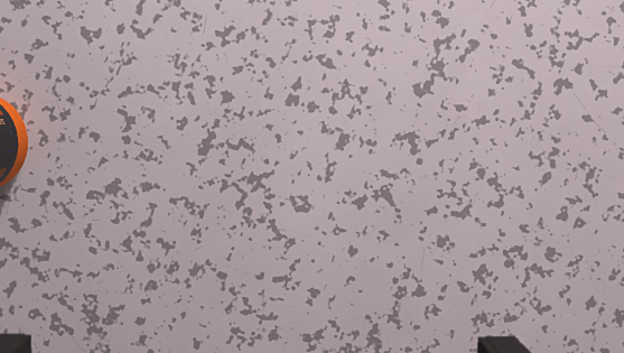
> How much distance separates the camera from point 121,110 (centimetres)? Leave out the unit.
40.7
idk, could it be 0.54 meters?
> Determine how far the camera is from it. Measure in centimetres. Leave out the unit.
40.7
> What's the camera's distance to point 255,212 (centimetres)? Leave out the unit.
41.4
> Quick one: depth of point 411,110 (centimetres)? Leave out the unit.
41.2
